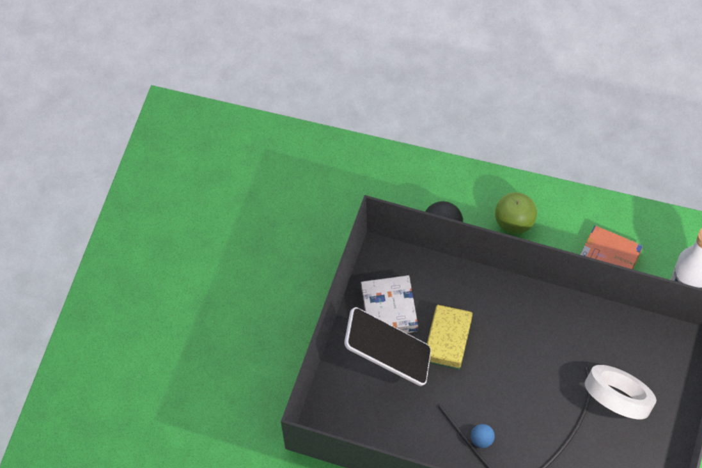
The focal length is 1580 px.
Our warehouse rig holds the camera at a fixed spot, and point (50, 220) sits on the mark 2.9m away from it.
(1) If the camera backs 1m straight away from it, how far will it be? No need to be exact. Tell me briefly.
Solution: That would be 3.9m.
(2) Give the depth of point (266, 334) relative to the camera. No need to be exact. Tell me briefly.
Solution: The depth of point (266, 334) is 2.2m.
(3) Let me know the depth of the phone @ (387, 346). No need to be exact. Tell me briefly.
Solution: The camera is separated from the phone @ (387, 346) by 2.1m.
